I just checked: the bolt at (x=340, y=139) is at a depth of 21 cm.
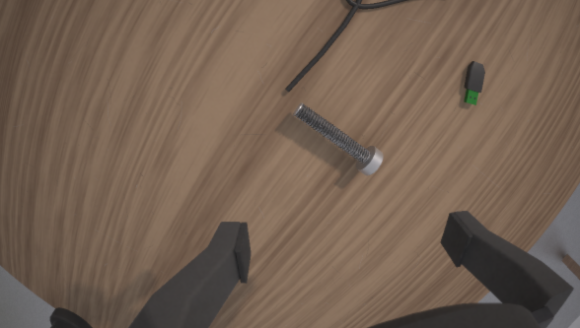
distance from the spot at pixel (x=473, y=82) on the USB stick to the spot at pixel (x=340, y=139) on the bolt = 13.3 cm
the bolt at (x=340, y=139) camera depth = 21 cm
